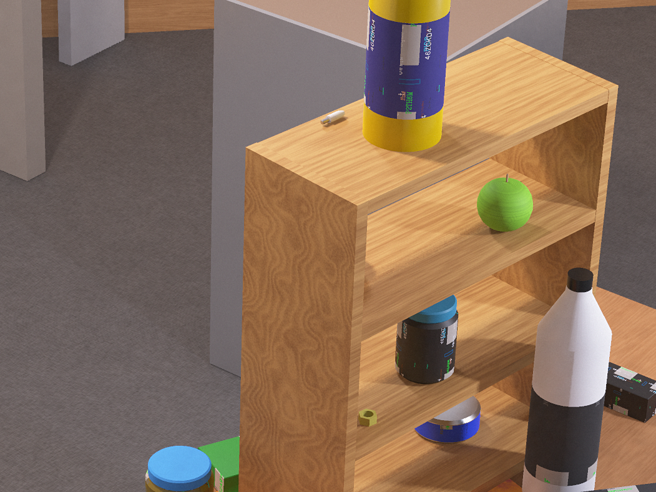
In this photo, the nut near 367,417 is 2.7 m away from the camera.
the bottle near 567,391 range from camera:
2.78 m
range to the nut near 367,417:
2.7 m
